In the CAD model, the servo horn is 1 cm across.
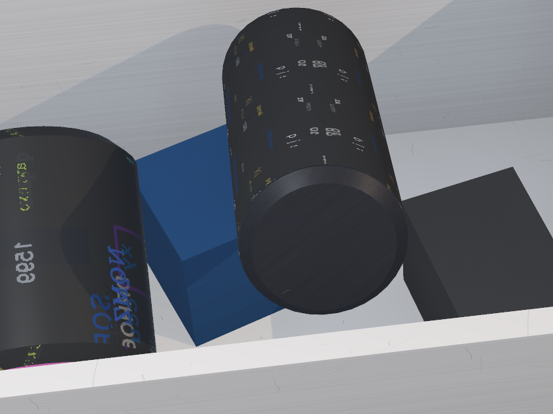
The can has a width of 5 cm.
